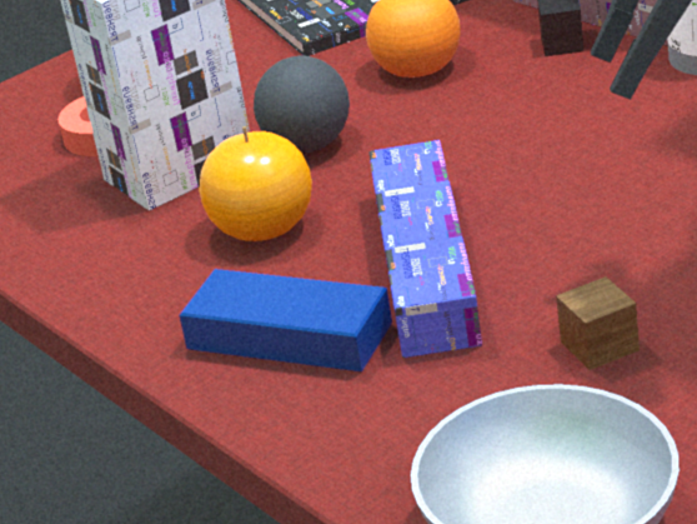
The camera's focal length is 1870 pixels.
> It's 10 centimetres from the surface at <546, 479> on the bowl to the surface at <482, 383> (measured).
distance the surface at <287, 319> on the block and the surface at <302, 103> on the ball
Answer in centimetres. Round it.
23
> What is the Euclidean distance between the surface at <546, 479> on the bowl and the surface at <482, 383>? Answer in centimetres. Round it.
10
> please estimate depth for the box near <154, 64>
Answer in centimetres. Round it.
125
